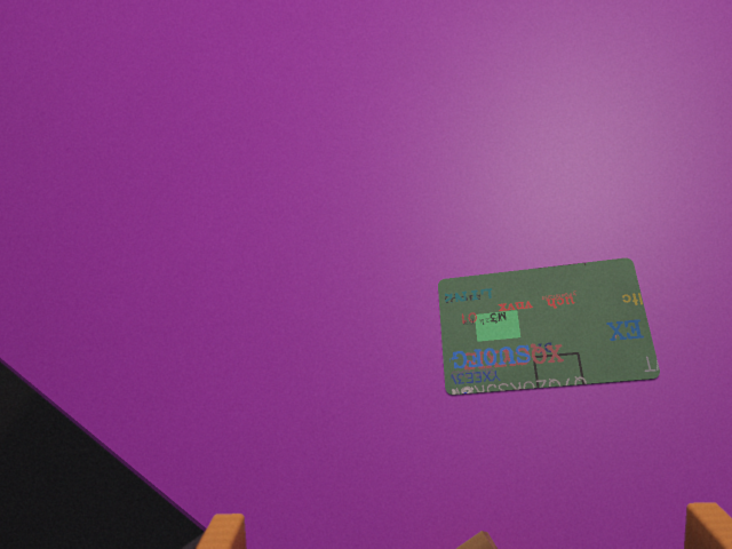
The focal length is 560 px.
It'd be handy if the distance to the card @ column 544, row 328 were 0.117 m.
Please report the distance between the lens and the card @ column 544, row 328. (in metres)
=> 0.236
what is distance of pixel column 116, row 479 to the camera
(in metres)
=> 1.255
